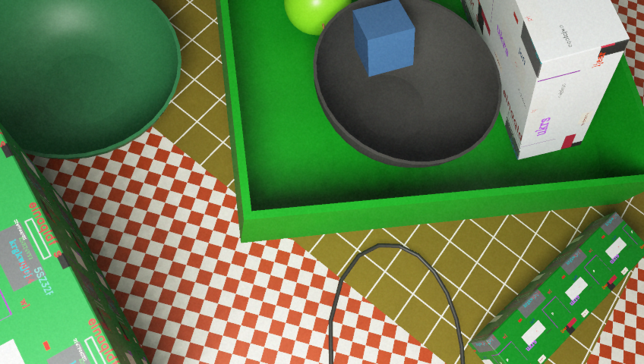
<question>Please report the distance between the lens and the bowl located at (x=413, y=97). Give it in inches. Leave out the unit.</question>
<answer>23.2</answer>
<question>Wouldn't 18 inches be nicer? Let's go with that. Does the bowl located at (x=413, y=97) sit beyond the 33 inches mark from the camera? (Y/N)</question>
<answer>N</answer>
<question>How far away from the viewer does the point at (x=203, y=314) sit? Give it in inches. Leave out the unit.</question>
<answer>19.1</answer>
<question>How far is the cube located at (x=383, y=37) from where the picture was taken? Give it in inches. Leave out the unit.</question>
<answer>20.2</answer>
